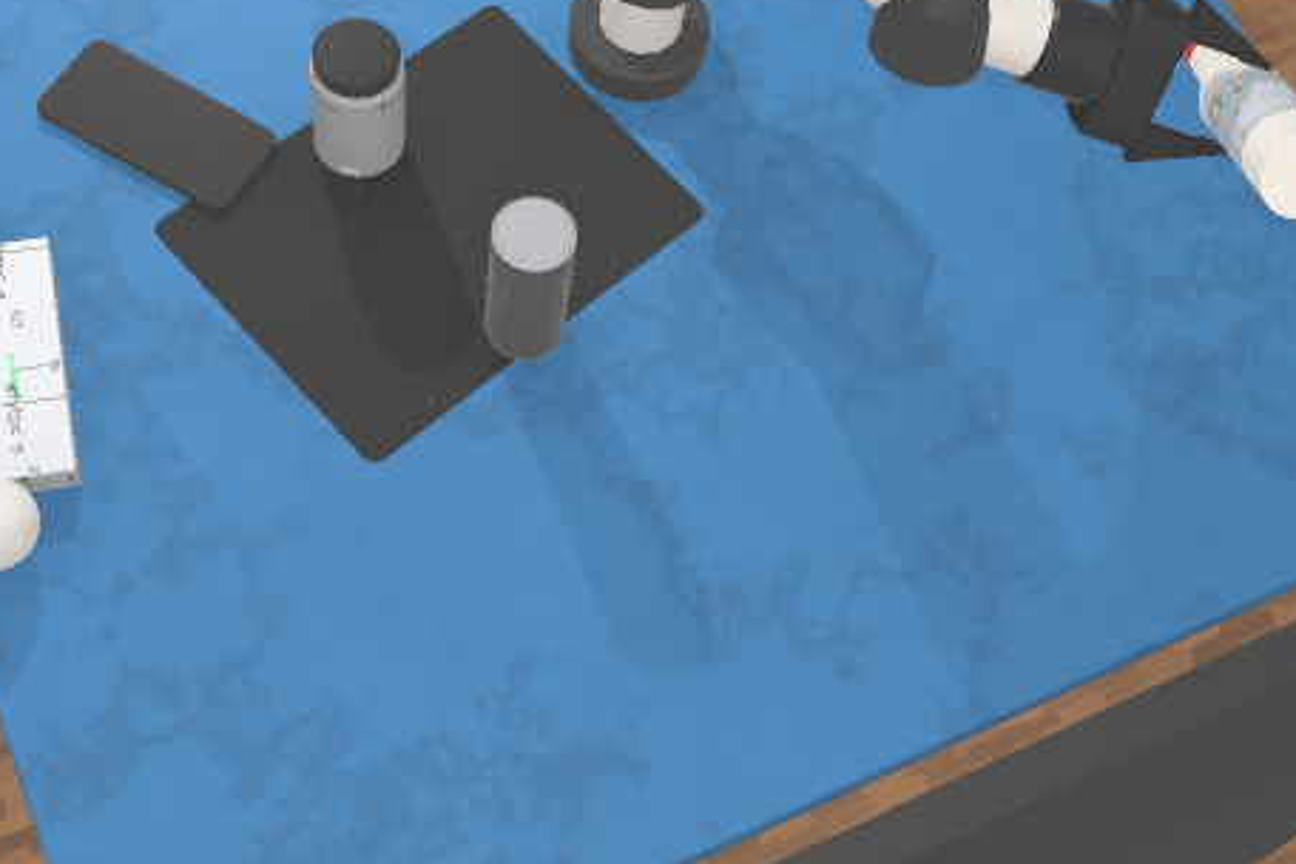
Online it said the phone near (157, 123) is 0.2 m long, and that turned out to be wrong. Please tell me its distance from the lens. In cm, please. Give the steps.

Physical size ≈ 15.0 cm
Edges: (63, 73), (252, 176)
Apparent size = sqrt((252 - 63)^2 + (176 - 73)^2) = 215 px
Focal length ≈ 2140 px
Distance = focal length * physical size / apparent size = 2140 * 15.0 / 215 = 149.3 cm
